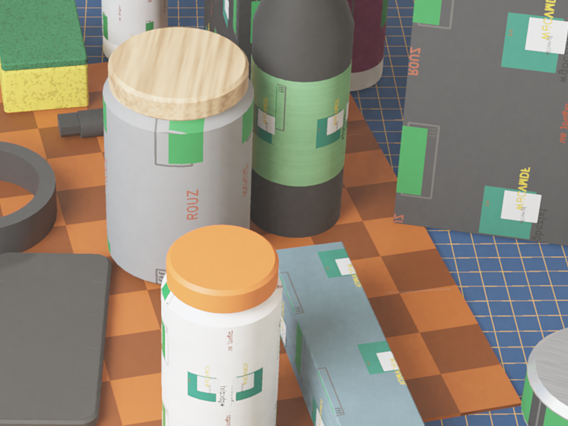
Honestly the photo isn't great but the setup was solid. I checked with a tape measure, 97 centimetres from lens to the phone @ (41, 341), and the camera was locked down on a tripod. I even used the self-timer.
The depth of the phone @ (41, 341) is 97 centimetres.
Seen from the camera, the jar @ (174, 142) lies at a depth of 95.6 centimetres.
